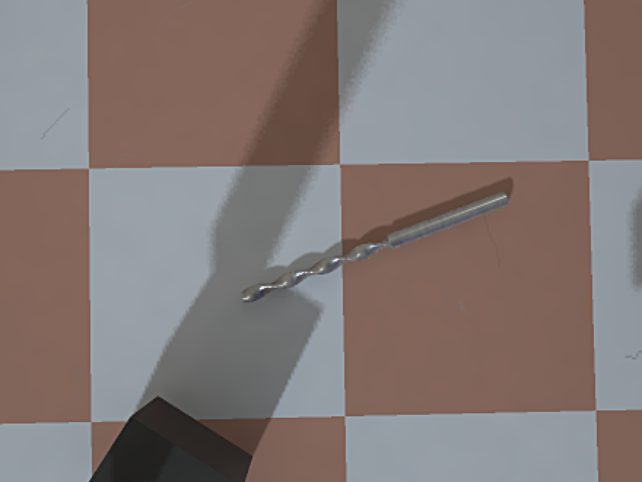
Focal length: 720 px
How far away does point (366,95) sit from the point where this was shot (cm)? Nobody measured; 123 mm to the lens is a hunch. 15.3 cm.
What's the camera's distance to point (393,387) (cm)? 14.9 cm.
